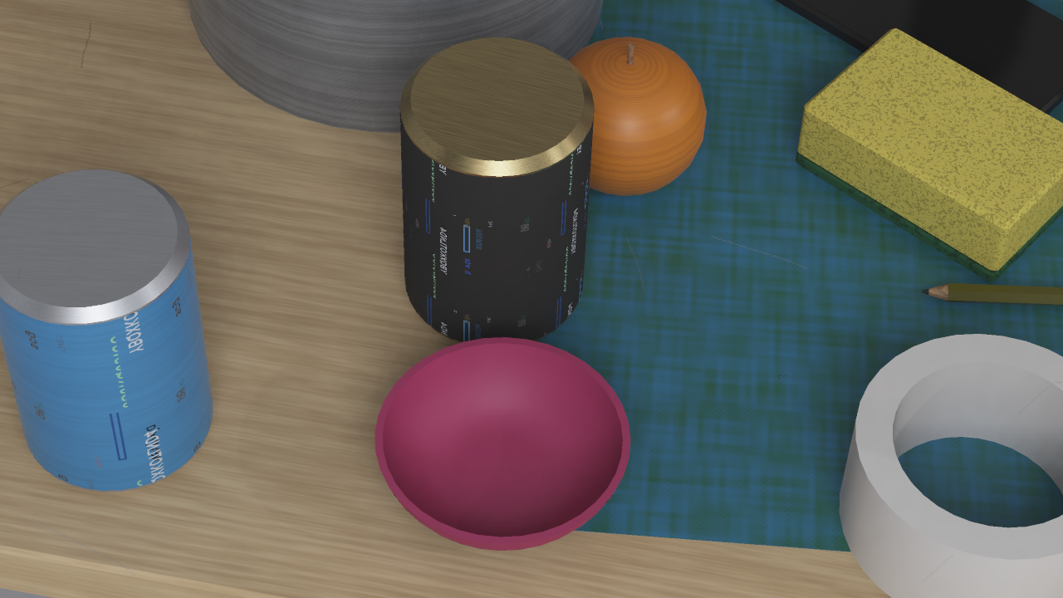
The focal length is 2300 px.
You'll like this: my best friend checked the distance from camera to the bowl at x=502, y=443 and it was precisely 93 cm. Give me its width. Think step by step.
Depth ~ 93.0 cm (your figure)
Edges: (375, 443), (629, 443)
Span in pixels = 629 - 375 = 254 px
Actual span = depth * span in pixels / focal length = 93.0 * 254 / 2300 = 10.3 cm
